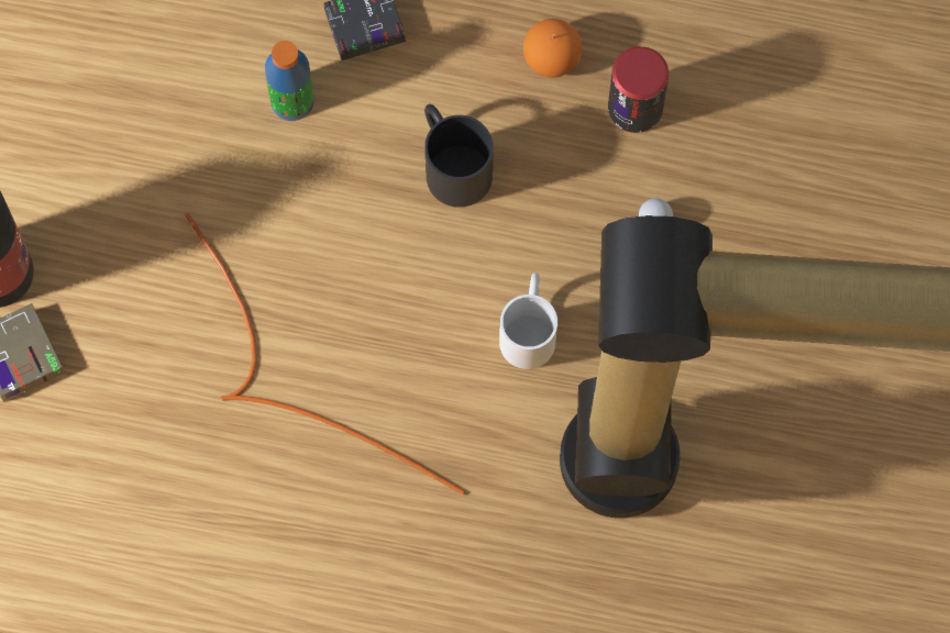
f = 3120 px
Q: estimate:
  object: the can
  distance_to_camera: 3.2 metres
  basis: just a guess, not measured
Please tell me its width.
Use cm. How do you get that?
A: Distance ~ 360.4 cm
Edge pixels: (611, 86), (665, 93)
Size in pixels = sqrt((665 - 611)**2 + (93 - 86)**2) = 54 px
True size = distance * size in pixels / focal length = 360.4 * 54 / 3120 = 6.2 cm
